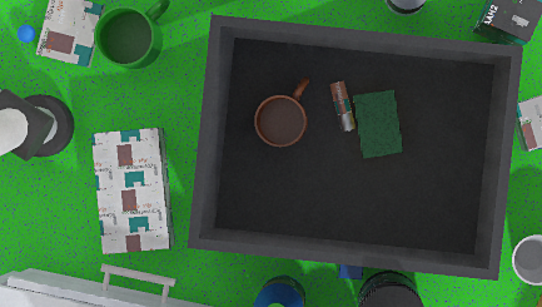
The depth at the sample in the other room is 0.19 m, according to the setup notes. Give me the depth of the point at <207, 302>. 2.05 m
